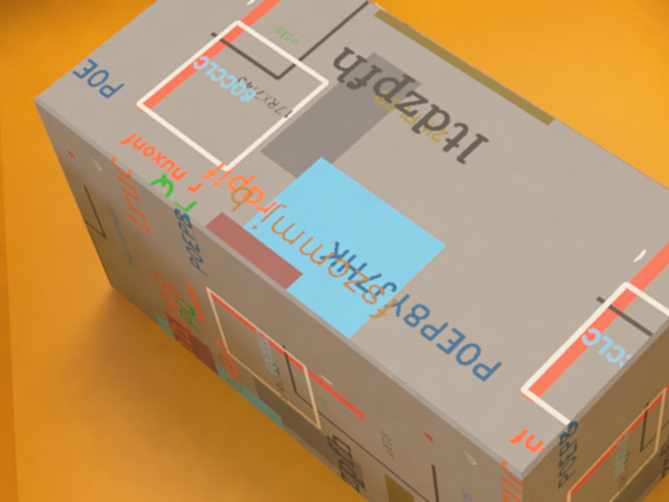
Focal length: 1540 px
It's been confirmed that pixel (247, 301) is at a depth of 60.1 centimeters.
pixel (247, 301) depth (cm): 60.1
